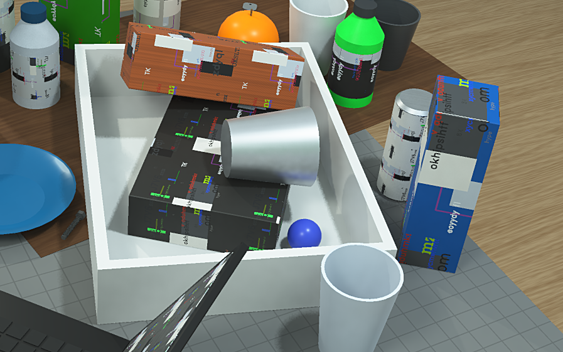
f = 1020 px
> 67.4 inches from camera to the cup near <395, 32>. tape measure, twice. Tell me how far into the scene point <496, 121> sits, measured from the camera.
48.6 inches.
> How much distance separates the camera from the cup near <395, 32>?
67.4 inches.
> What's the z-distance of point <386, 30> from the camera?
67.3 inches.
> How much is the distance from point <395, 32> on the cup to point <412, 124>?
13.9 inches.
